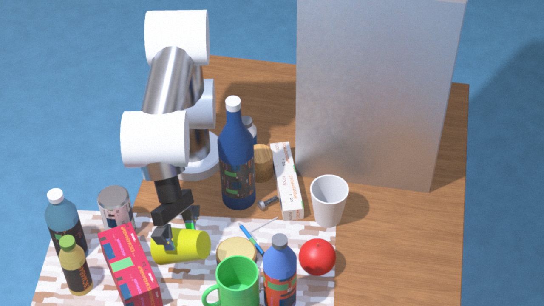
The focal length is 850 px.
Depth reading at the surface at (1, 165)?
2.99 m or so.

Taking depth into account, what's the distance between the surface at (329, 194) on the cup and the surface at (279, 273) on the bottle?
About 0.31 m.

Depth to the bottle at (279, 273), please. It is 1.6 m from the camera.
That's 1.6 m.

